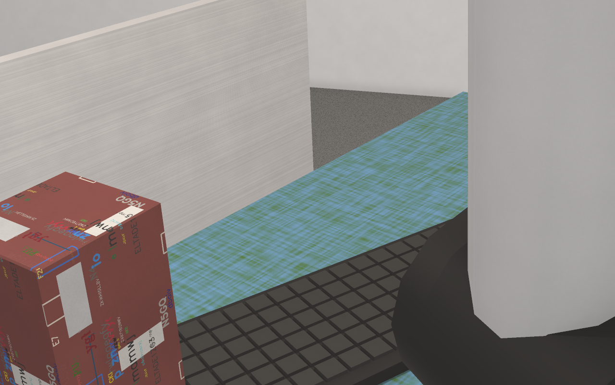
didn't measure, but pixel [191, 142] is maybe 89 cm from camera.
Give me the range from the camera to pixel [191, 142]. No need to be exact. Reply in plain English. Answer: Roughly 110 cm from the viewpoint.
